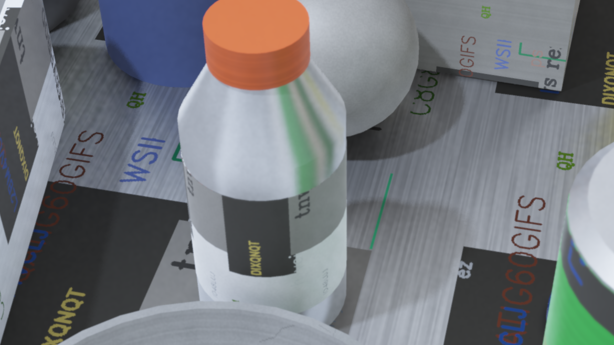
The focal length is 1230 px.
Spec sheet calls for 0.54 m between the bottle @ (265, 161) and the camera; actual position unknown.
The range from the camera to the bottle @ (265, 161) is 0.35 m.
